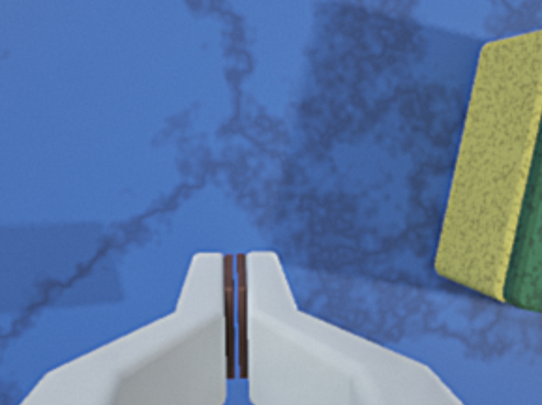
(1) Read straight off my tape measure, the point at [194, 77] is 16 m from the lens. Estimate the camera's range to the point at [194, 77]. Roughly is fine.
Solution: That 16 m doesn't fit this picture. I'd estimate 16cm.
